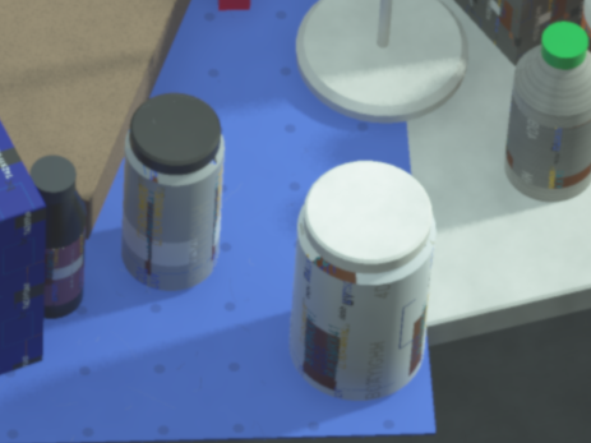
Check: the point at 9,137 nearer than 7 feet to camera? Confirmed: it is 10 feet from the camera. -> No.
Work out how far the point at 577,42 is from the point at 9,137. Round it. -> ~1 foot.
